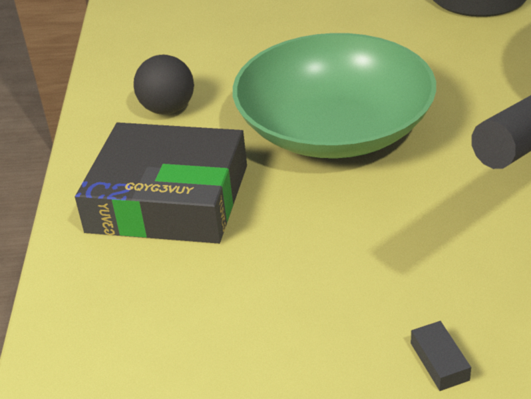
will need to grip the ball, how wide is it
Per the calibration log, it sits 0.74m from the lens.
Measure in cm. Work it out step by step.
Depth = 74.0 cm (your figure)
Endpoints: (133, 84), (193, 84)
Span in pixels = 193 - 133 = 60 px
Focal length: about 910 px
Physical span = depth * span in pixels / focal length = 74.0 * 60 / 910 = 4.9 cm
